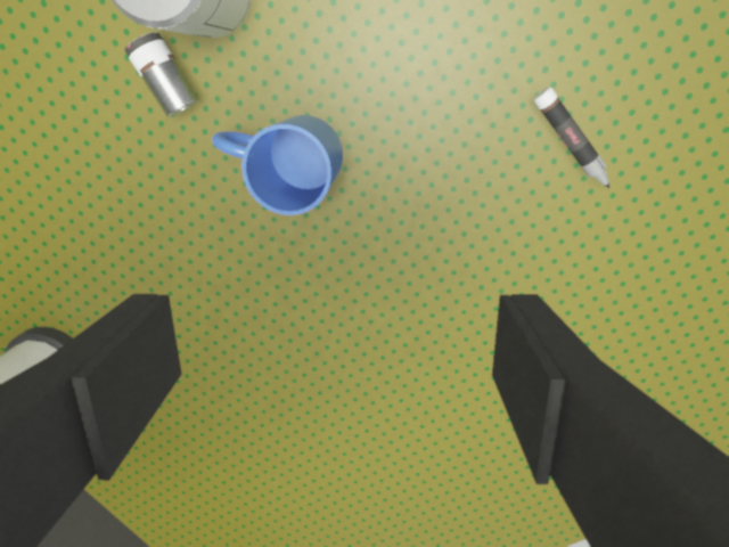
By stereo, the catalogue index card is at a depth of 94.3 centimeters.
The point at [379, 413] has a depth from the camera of 56.7 centimeters.
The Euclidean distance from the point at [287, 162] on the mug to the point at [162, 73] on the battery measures 12.7 centimeters.
